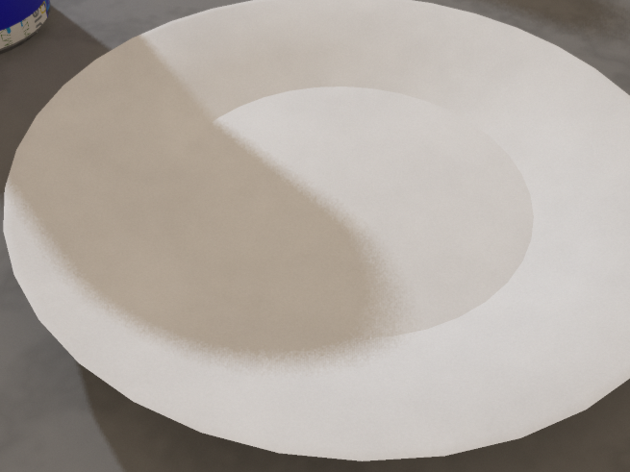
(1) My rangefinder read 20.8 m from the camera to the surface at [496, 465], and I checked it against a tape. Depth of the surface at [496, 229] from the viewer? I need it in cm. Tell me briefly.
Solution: Somewhere near 26.6 cm.
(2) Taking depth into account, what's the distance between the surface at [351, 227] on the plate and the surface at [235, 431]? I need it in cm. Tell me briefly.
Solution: Straight line: 9.5 cm.
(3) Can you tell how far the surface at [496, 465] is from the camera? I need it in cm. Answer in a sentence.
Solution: 20.8 m can't be right. It looks like about 20.8 cm.
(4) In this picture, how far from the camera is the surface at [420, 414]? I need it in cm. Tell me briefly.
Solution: Around 20 cm.
